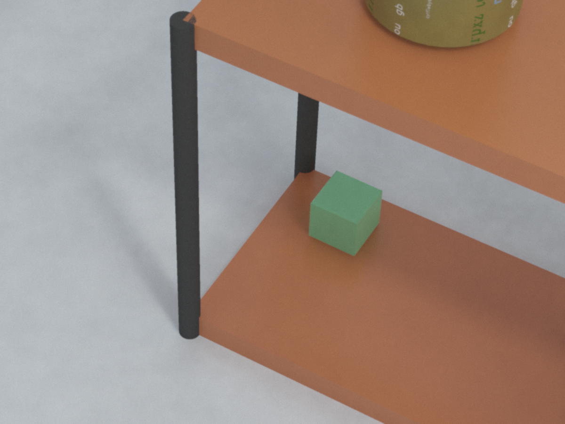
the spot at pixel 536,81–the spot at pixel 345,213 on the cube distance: 0.255m
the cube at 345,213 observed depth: 1.098m
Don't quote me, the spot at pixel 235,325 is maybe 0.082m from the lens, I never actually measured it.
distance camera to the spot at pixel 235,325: 1.078m
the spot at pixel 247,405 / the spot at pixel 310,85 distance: 0.264m
